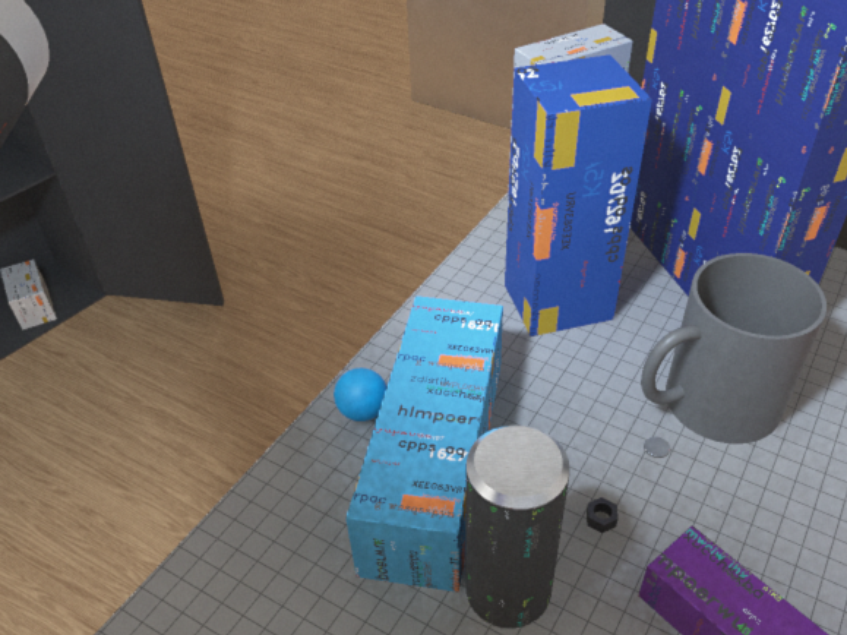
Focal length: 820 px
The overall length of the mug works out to 135 millimeters.
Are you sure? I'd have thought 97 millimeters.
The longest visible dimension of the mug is 135 millimeters.
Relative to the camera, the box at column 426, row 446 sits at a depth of 507 millimeters.
